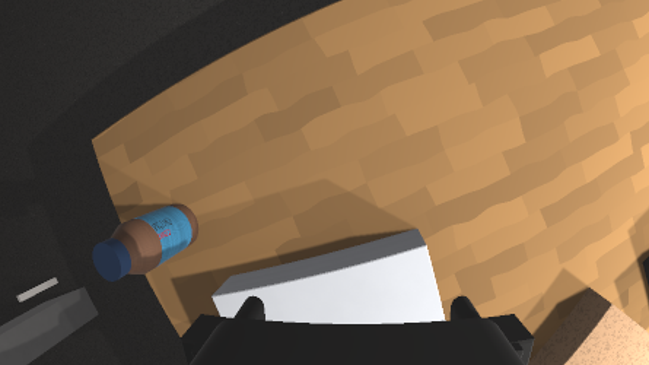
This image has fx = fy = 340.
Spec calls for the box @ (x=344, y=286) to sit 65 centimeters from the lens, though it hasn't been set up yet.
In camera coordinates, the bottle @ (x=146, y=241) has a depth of 24 centimeters.
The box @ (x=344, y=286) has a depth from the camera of 26 centimeters.
